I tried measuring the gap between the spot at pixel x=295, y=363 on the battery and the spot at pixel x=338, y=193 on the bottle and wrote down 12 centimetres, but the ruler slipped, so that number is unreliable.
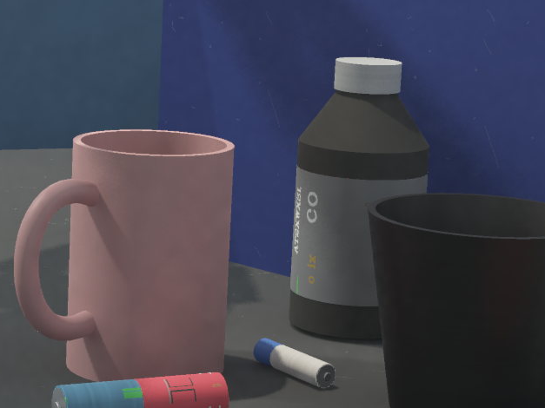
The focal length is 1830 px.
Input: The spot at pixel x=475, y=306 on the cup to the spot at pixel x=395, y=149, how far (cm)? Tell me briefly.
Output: Straight line: 14.2 centimetres.
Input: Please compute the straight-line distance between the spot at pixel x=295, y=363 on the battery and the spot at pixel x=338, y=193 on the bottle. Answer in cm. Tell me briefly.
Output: They're about 9.1 centimetres apart.
